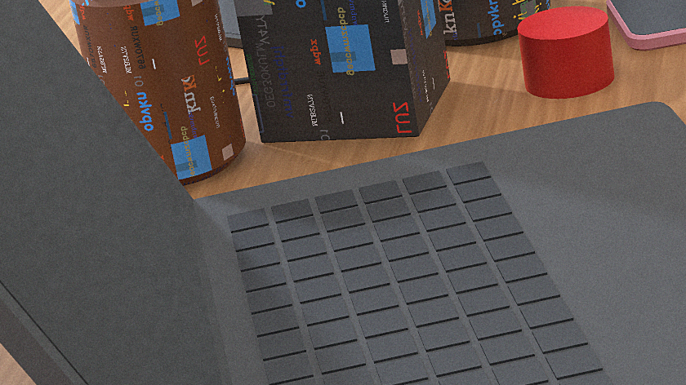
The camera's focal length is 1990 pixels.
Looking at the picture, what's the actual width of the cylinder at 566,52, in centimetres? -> 4.1
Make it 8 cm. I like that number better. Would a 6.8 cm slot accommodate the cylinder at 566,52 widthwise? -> Yes.
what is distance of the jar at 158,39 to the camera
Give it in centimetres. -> 87.4
